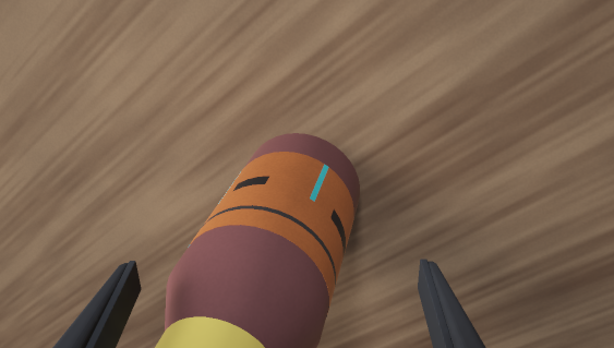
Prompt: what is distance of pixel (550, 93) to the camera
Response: It's 16.4 cm away.

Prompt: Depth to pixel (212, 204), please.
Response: The camera is 21.5 cm from pixel (212, 204).

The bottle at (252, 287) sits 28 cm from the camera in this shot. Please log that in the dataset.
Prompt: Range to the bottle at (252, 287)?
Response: The answer is 28 cm.

